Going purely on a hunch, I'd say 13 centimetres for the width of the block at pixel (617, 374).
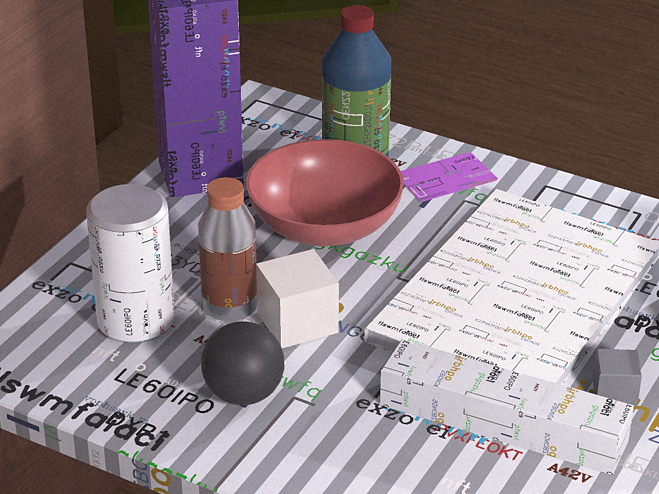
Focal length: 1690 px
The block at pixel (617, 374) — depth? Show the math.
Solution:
Actual size ≈ 3.8 cm
Edge pixels: (593, 373), (641, 379)
Apparent size = √((641 − 593)² + (379 − 373)²) = 48 px
Depth = focal length × actual size ÷ apparent size = 1690 × 3.8 ÷ 48 = 133.8 cm
